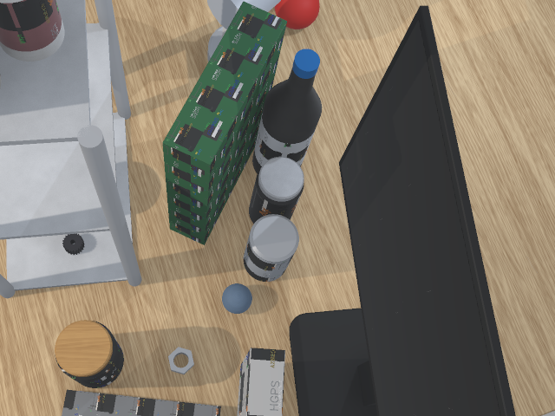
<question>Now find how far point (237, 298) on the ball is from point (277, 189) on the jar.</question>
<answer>6.6 inches</answer>
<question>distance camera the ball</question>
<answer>38.3 inches</answer>
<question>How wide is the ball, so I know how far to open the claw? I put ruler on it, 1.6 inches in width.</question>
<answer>1.6 inches</answer>
